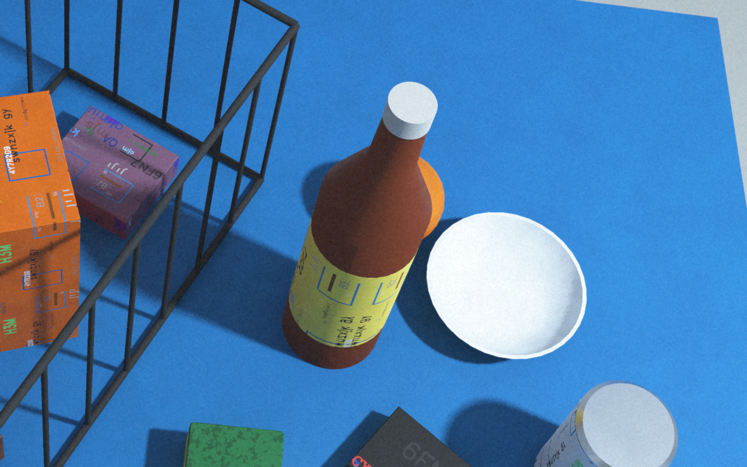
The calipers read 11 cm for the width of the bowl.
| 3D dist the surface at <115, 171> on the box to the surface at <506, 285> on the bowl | 28 cm. |
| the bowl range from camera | 97 cm. |
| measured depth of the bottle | 77 cm. |
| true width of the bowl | 11 cm. |
